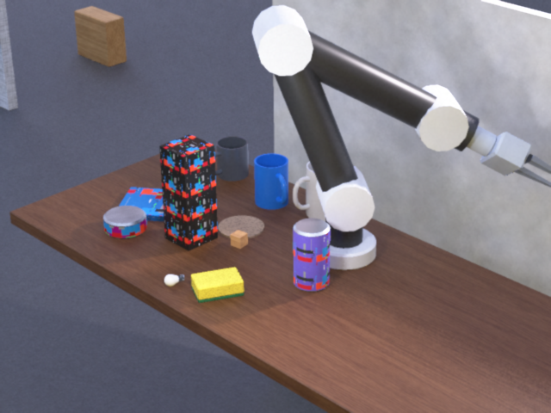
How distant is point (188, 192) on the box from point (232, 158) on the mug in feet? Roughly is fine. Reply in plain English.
Around 1 ft.
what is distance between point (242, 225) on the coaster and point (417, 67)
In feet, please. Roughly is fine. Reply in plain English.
About 2 ft, straight-line.
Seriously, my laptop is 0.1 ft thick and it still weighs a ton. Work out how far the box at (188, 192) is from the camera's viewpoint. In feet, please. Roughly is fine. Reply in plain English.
Maybe 7 ft.
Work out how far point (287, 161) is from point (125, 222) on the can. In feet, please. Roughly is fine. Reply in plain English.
approx 1 ft
